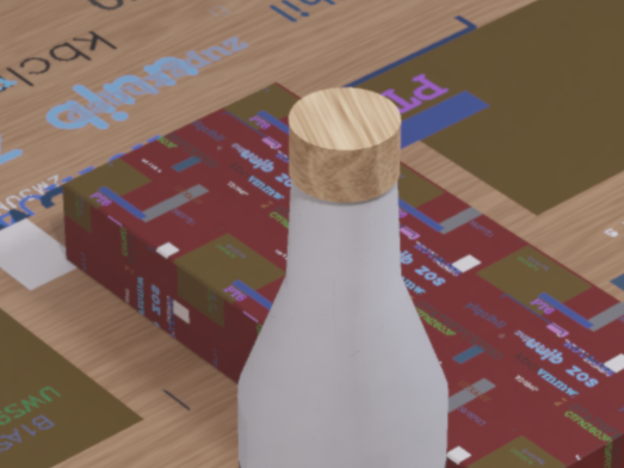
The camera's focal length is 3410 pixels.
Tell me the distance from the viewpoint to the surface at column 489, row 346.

115.5 cm

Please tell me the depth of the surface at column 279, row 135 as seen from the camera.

125.8 cm

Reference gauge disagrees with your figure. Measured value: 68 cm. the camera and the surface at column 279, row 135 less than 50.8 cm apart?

No

